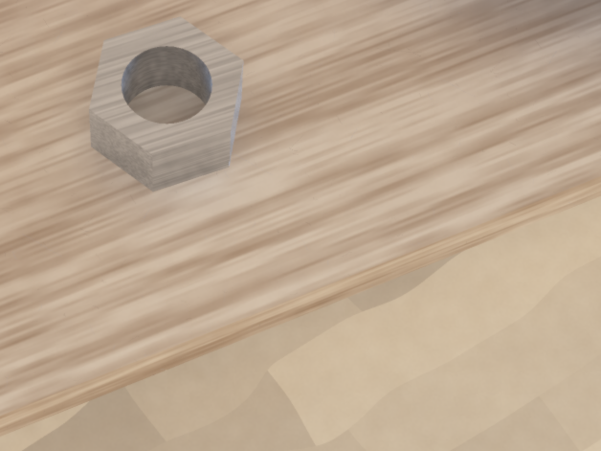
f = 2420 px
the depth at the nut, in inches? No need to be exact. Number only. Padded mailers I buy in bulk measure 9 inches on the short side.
22
